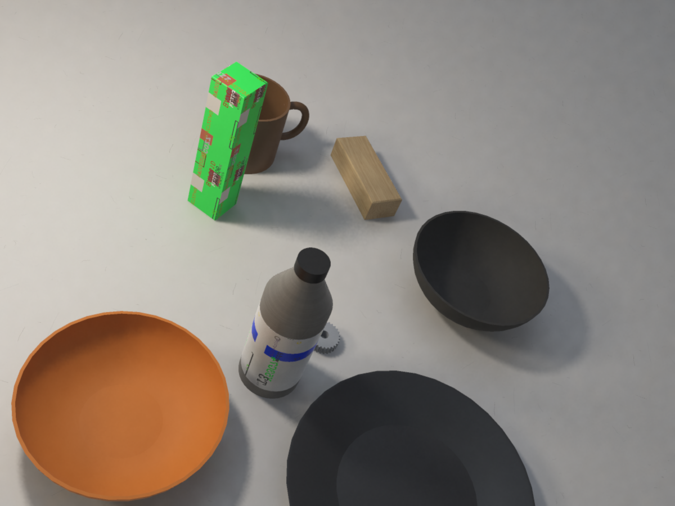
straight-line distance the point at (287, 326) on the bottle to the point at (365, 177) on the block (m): 0.34
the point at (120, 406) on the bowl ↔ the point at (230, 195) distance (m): 0.29
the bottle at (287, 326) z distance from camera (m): 0.69
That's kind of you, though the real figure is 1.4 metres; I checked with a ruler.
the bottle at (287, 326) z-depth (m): 1.4
